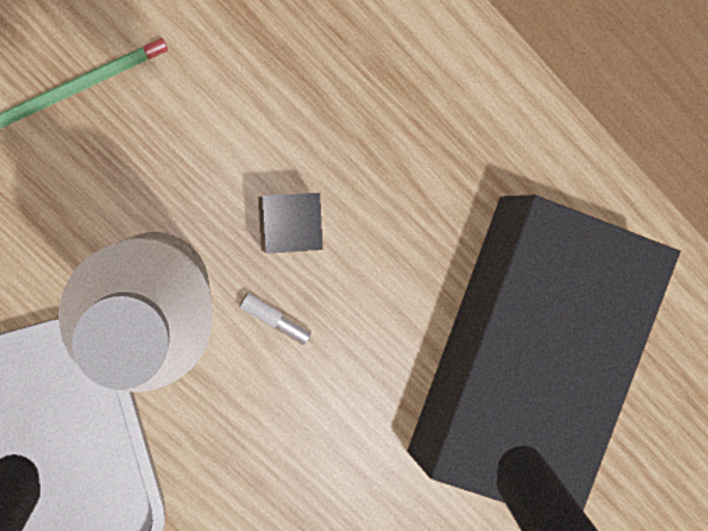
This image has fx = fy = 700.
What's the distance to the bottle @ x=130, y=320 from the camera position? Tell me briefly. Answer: Around 21.4 centimeters.
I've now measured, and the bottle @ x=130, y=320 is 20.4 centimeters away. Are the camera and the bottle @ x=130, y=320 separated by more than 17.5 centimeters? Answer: Yes.
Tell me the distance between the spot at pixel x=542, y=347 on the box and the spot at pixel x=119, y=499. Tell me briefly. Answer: Straight line: 24.4 centimeters.
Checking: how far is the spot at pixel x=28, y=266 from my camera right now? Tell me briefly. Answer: Depth: 35.8 centimeters.
